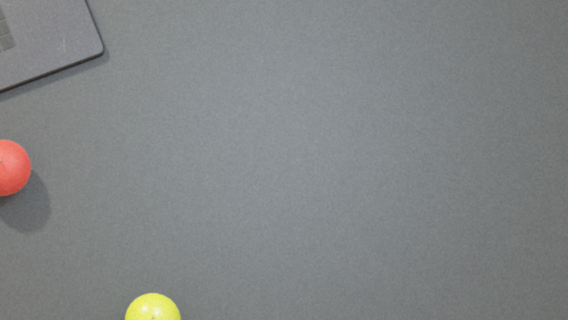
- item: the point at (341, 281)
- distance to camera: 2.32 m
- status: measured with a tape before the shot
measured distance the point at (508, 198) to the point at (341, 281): 0.26 m
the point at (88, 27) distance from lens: 2.36 m
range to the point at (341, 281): 2.32 m
